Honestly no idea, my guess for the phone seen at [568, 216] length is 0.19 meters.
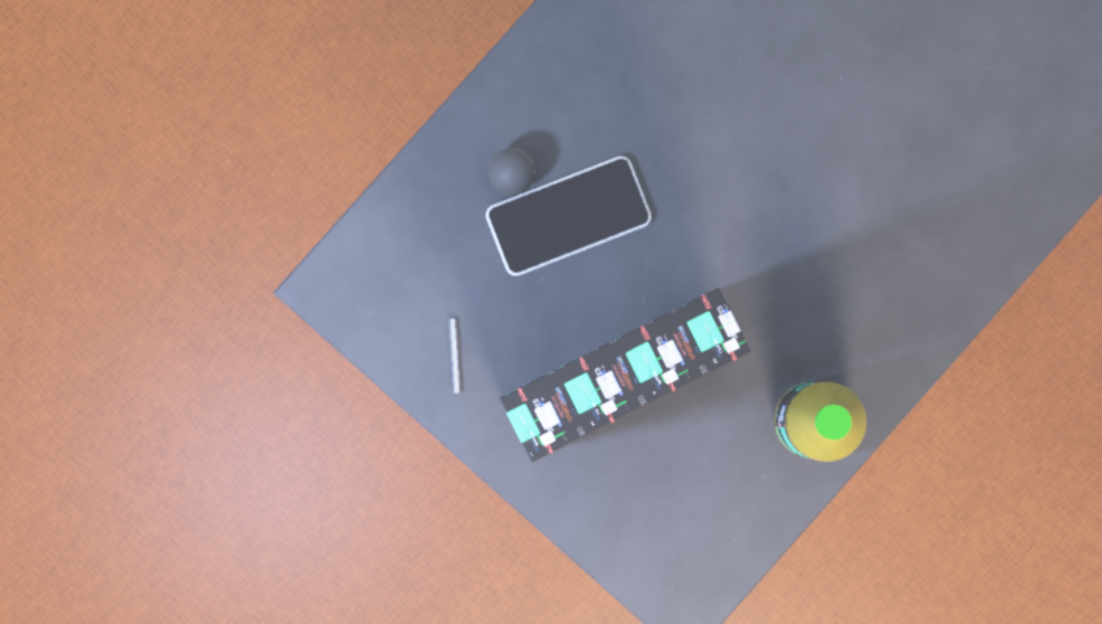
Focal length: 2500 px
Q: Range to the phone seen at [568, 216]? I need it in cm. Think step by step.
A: Physical size ≈ 14.2 cm
Edges: (496, 243), (639, 188)
Size in pixels = √((639 - 496)² + (243 - 188)²) = 153 px
Depth = focal length × physical size / size in pixels = 2500 × 14.2 / 153 = 232.0 cm
